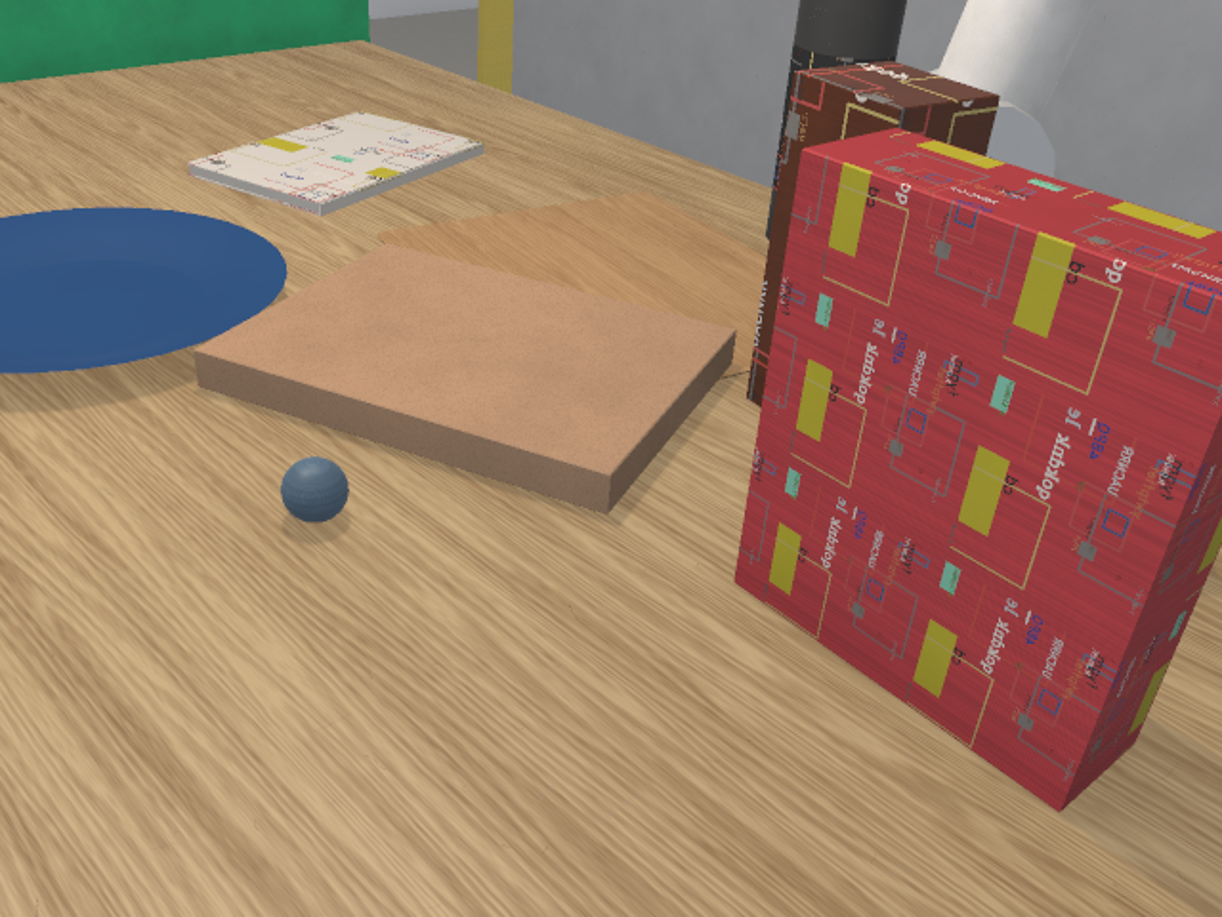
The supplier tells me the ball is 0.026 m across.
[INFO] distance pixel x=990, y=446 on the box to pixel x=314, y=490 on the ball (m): 0.257
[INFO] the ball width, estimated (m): 0.026
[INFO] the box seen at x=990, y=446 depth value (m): 0.339
